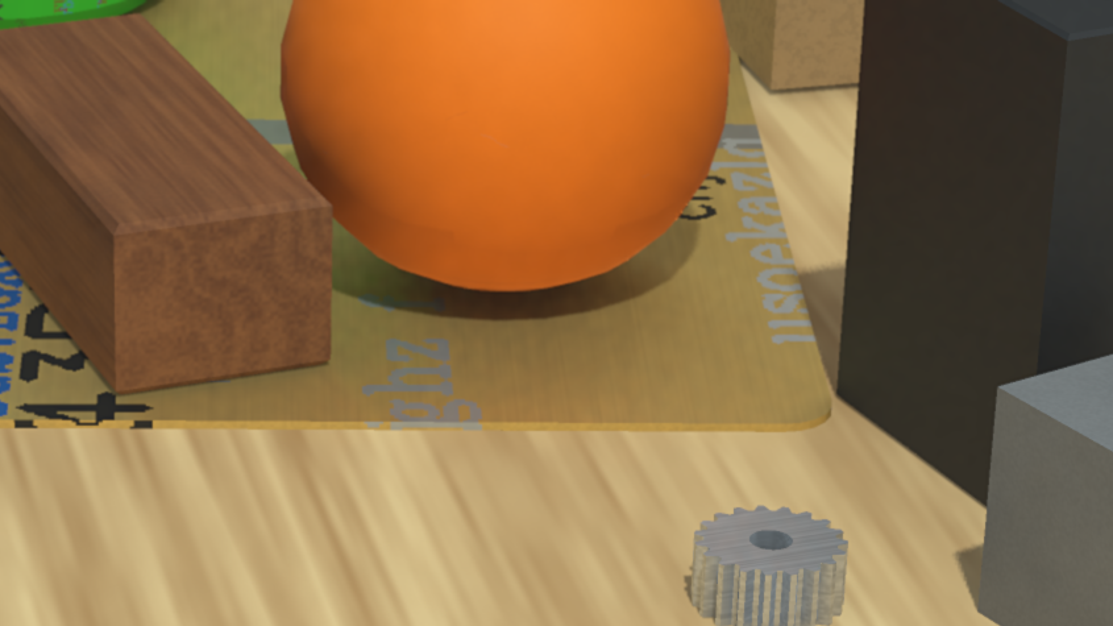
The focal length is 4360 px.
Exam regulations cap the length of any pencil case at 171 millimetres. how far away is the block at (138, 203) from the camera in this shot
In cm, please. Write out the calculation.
Physical size ≈ 4.9 cm
Edge pixels: (30, 286), (240, 115)
Size in pixels = √((240 - 30)² + (286 - 115)²) = 271 px
Depth = focal length · physical size / size in pixels = 4360 · 4.9 / 271 = 78.8 cm
